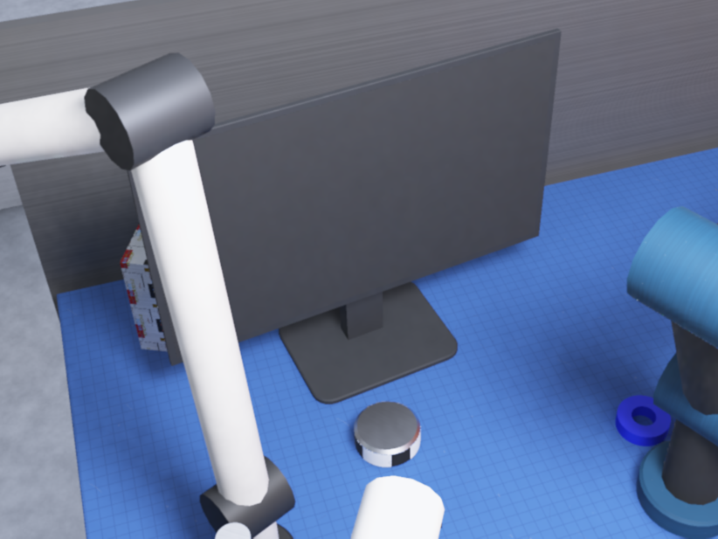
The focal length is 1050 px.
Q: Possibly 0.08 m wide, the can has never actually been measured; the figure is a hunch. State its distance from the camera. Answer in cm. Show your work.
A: Physical size ≈ 8.2 cm
Endpoints: (355, 434), (419, 434)
Size in pixels = 419 − 355 = 64 px
Distance = focal length × physical size / size in pixels = 1050 × 8.2 / 64 = 134.5 cm
